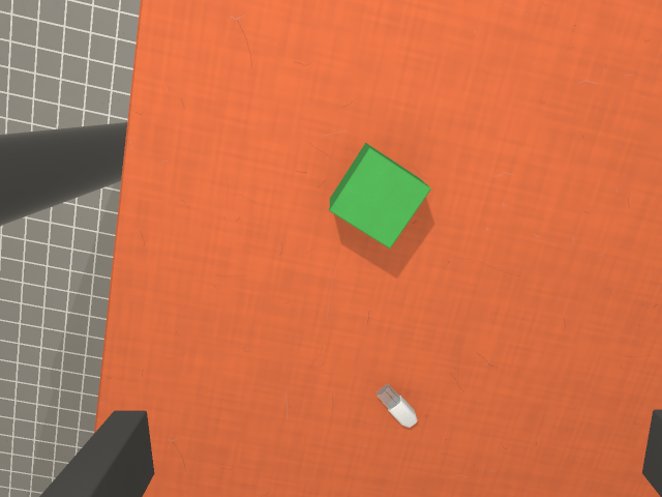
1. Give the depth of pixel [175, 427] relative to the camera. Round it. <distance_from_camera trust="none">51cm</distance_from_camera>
42cm.
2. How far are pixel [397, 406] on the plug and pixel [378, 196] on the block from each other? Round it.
17cm.
